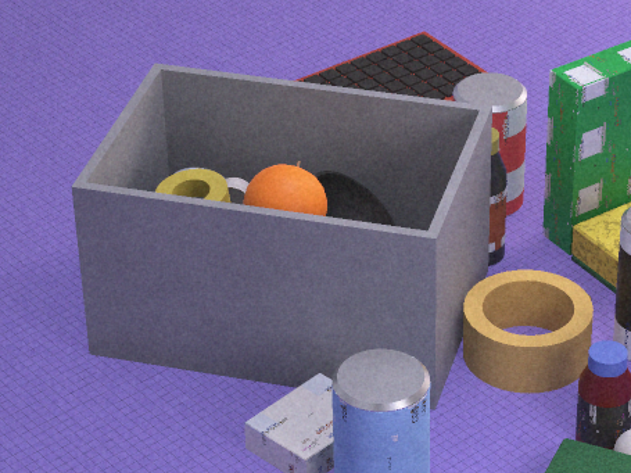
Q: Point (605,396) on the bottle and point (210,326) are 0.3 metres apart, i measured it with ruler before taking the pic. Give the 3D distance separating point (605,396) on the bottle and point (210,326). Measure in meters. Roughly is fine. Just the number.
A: 0.3
